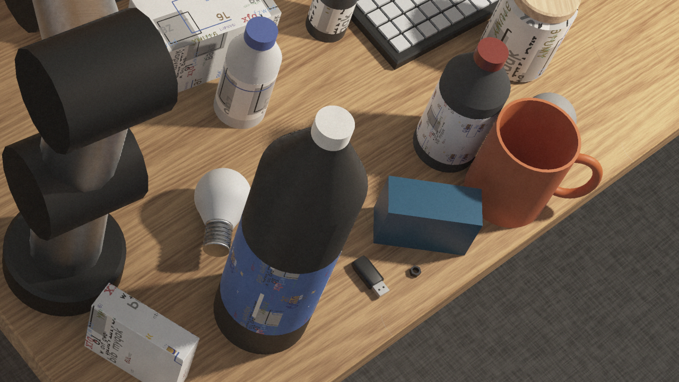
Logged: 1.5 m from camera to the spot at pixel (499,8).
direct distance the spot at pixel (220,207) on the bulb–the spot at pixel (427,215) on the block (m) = 0.19
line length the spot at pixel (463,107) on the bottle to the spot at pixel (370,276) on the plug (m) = 0.18
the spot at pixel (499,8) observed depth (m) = 1.5
